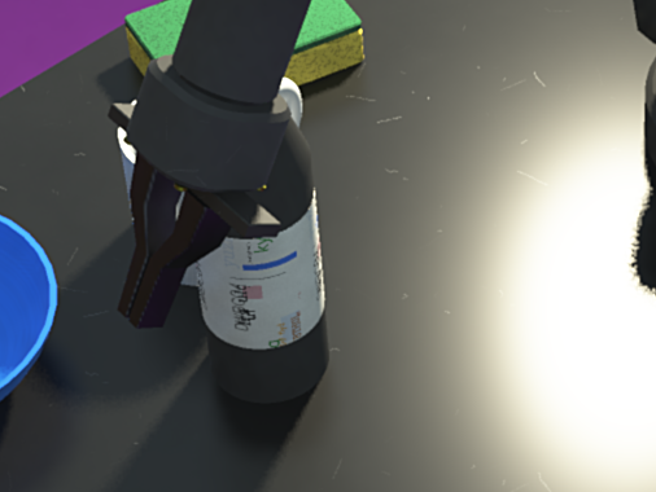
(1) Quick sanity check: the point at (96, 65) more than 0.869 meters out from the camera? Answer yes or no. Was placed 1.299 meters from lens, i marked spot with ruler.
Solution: yes
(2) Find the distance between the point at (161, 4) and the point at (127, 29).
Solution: 0.021 meters
